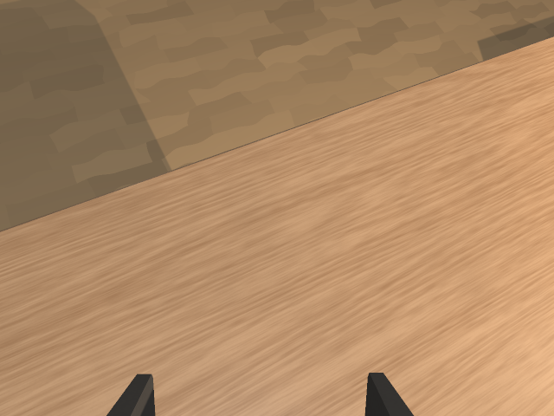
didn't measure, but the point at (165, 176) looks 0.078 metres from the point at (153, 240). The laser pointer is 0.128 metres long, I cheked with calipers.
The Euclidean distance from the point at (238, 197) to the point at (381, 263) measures 0.106 metres.
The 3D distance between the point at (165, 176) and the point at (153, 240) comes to 0.047 metres.
